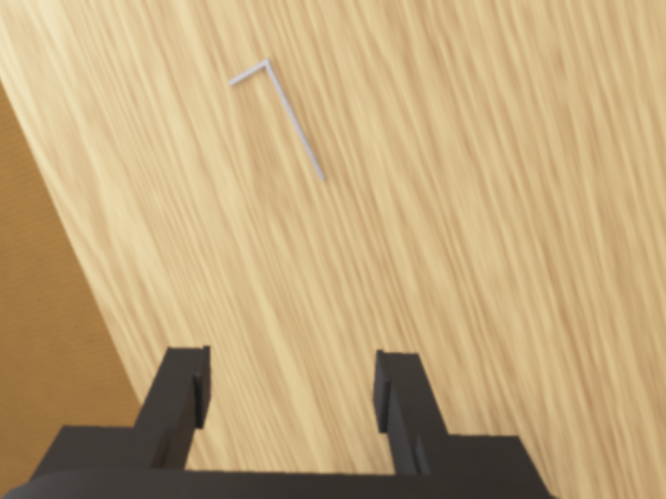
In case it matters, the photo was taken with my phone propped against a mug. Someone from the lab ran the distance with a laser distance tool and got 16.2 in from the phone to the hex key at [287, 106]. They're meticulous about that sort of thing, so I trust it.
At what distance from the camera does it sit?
The answer is 16.2 in.

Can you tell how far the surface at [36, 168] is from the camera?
56.5 in.

